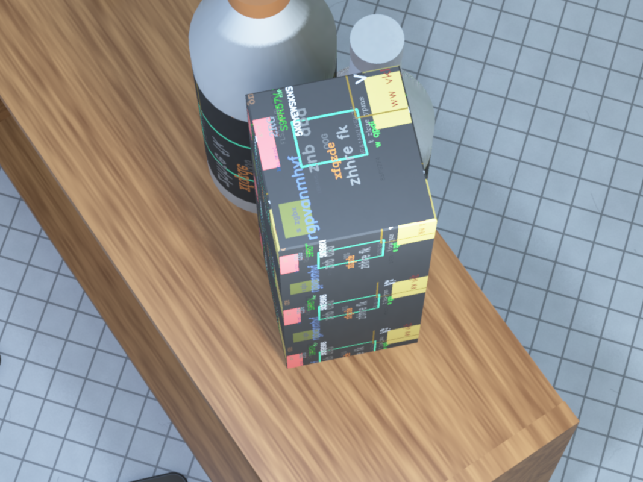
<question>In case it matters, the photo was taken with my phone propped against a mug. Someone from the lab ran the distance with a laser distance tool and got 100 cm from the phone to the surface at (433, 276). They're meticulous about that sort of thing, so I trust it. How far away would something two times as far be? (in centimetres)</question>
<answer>200</answer>
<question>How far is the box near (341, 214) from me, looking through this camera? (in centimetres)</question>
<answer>81.3</answer>
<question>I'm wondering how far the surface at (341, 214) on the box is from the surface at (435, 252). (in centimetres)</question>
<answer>19.8</answer>
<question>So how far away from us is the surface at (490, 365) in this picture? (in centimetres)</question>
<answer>98.4</answer>
